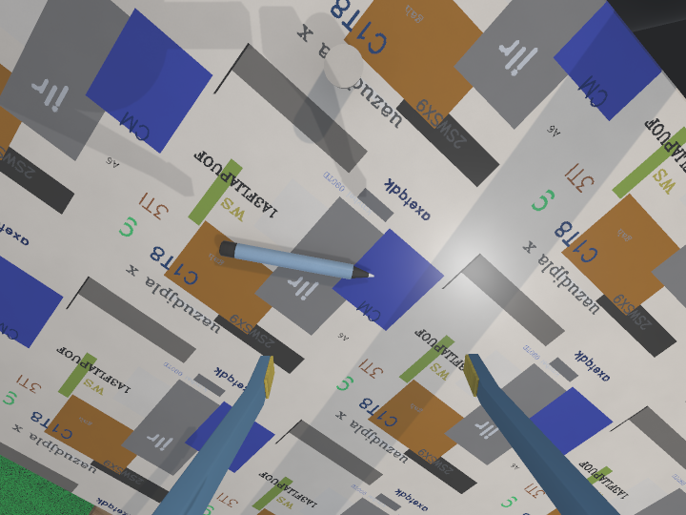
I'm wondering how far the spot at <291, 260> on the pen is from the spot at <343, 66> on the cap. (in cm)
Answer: about 12.6cm
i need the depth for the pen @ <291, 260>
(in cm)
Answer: about 27.6cm
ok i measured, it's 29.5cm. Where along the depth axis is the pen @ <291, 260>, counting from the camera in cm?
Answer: 29.5cm
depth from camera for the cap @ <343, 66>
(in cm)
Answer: about 23cm
